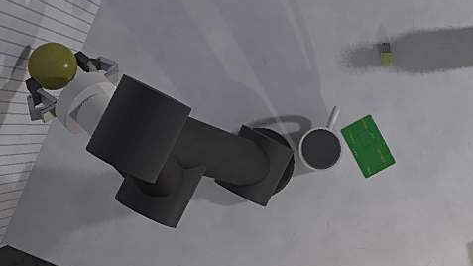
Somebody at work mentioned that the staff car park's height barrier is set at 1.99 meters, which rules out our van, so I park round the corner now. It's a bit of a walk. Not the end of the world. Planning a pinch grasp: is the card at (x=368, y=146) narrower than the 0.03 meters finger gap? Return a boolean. False
